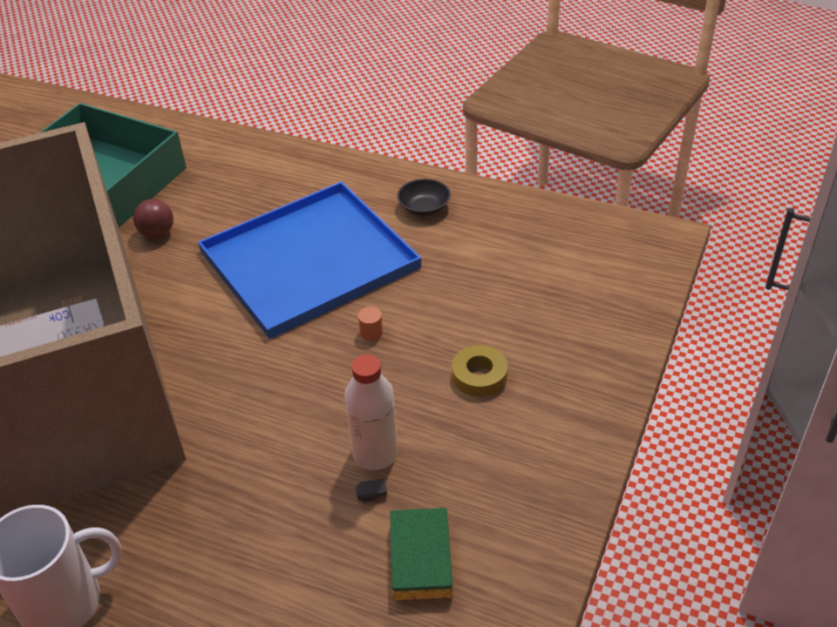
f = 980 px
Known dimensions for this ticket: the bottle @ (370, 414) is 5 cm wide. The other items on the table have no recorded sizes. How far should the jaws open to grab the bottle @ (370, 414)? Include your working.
True size = 5.0 cm (as stated)
Answer: 5.0 cm
